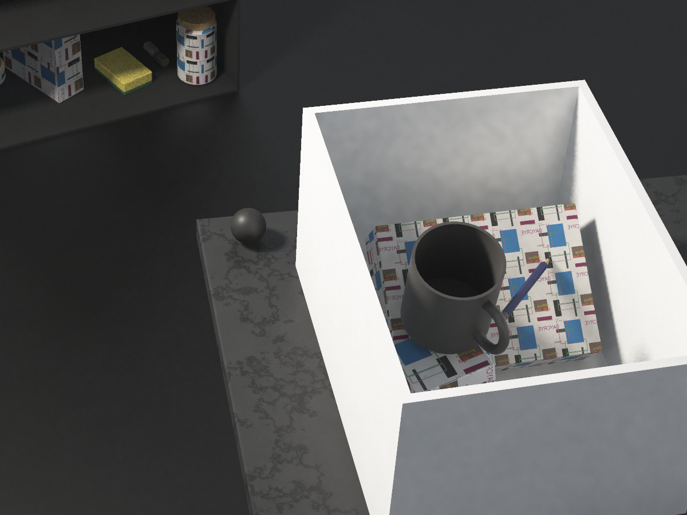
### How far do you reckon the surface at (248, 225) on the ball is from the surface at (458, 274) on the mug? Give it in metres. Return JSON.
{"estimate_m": 0.28}

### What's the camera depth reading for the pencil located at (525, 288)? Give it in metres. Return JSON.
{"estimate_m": 1.59}

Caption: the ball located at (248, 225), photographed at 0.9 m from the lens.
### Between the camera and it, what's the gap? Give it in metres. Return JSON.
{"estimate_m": 0.9}

